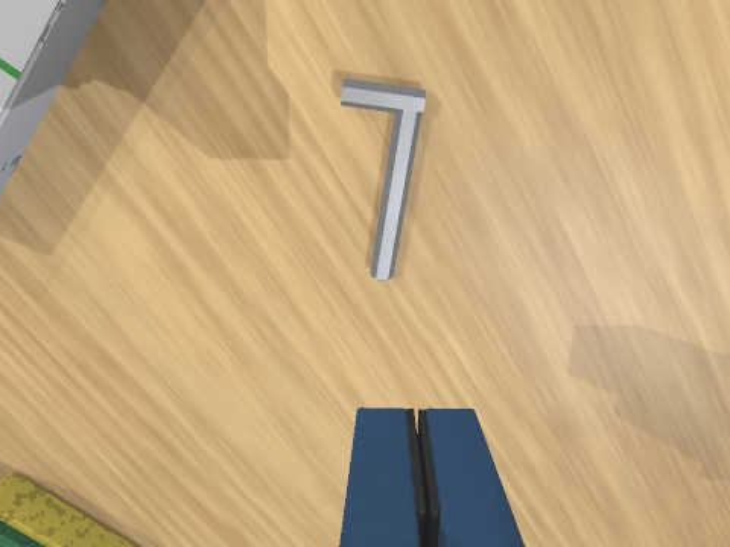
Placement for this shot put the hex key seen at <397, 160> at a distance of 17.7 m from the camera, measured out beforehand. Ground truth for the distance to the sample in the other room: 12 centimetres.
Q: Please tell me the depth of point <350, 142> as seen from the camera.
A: That's 18.1 centimetres.
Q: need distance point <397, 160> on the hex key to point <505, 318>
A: Close to 6.6 centimetres.
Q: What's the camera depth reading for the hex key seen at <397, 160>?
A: About 17.7 centimetres, going by the photo. Is 17.7 m a typo?
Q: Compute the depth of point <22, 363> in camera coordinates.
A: I'd say 21.3 centimetres.
